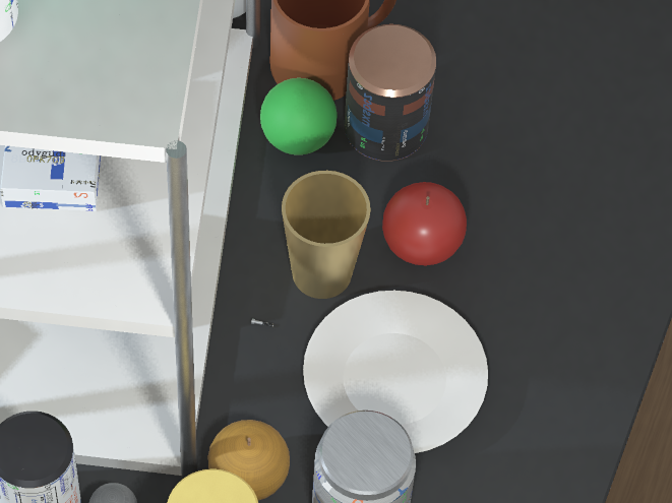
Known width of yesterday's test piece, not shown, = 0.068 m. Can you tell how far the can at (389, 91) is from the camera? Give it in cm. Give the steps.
Real size ≈ 7.1 cm
Edges: (347, 89), (431, 96)
Apparent size = √((431 − 347)² + (96 − 89)²) = 84 px
Focal length ≈ 2490 px
Distance = focal length × real size / apparent size = 2490 × 7.1 / 84 = 210.5 cm
